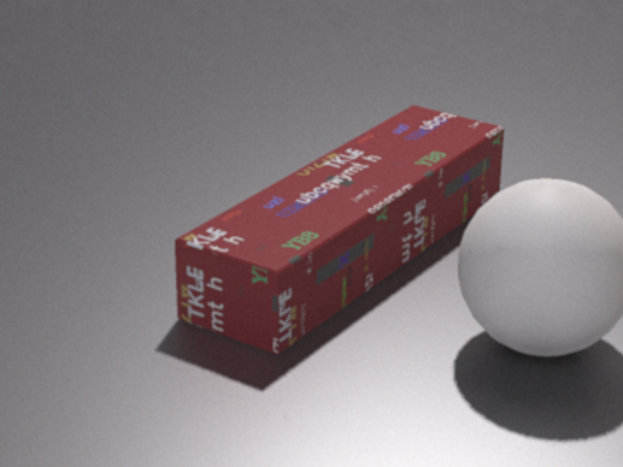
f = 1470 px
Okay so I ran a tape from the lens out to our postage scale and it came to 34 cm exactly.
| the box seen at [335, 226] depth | 58 cm. |
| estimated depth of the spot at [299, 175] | 62 cm. |
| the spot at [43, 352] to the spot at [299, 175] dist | 14 cm. |
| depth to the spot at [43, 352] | 56 cm. |
